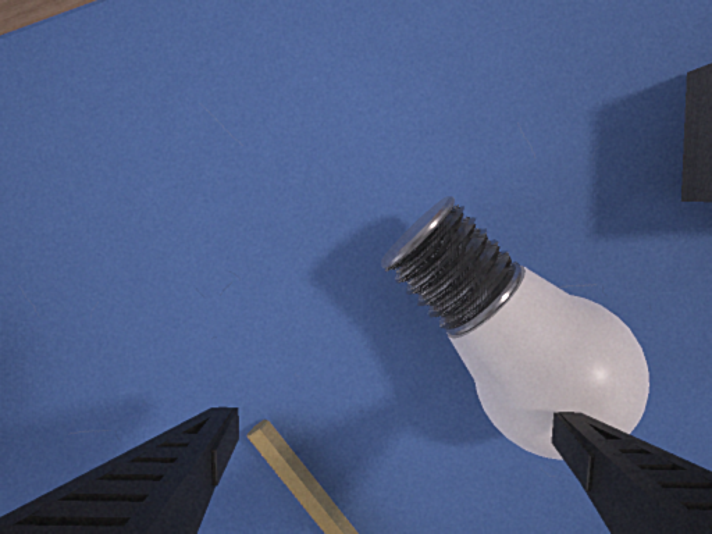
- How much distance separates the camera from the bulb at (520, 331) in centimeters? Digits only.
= 11.9
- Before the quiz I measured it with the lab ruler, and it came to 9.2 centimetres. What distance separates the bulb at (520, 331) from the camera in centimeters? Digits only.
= 9.2
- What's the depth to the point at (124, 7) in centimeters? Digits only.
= 11.3
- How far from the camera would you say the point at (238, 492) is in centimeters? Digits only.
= 12.8
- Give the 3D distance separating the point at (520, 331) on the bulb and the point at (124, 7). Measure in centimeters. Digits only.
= 10.6
